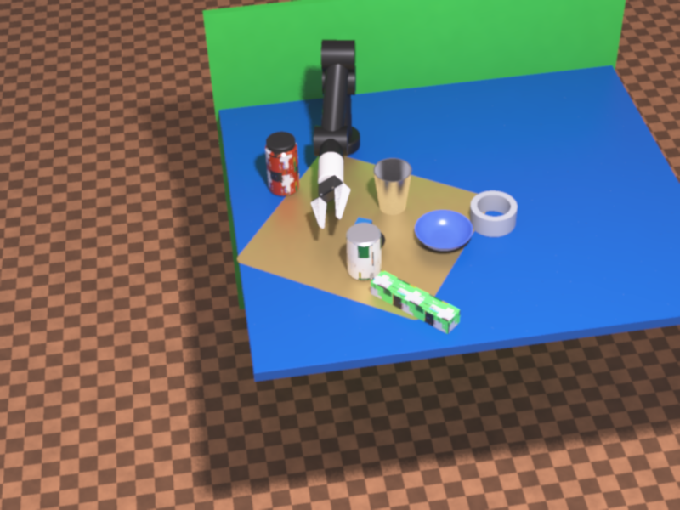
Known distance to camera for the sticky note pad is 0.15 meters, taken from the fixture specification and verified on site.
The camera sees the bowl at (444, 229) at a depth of 2.7 meters.
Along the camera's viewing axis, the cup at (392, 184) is 2.7 meters out.
